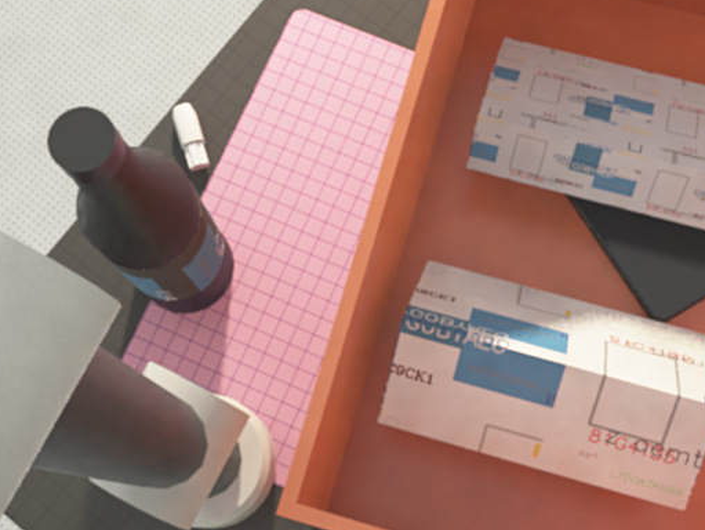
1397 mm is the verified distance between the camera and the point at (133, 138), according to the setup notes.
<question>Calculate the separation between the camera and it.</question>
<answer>1397 mm.</answer>
